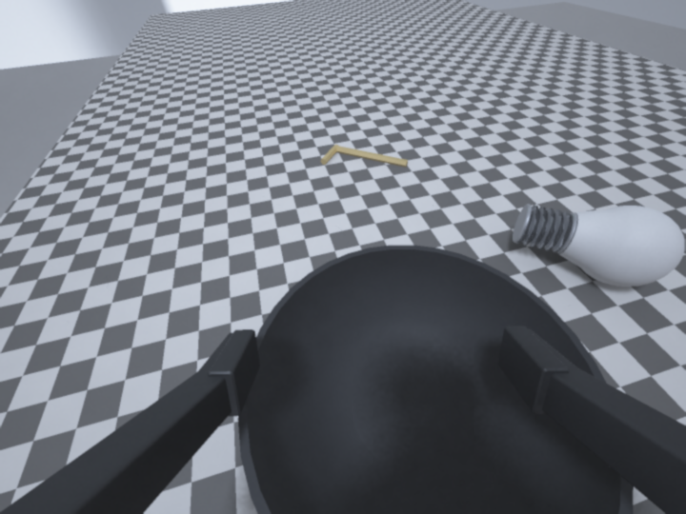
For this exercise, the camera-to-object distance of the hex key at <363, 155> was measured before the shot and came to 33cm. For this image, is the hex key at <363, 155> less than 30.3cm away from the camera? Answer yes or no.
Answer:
no
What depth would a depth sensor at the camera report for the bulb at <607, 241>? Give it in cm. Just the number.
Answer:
18.5
